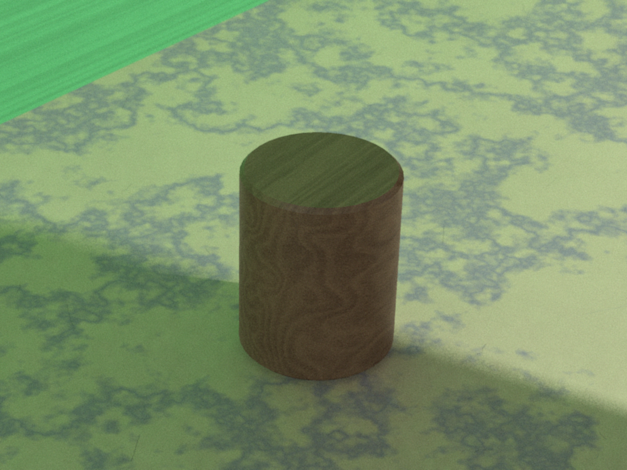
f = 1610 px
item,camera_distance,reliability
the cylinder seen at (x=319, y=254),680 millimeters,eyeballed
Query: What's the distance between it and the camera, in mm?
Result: 456
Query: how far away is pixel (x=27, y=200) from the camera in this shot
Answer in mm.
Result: 566
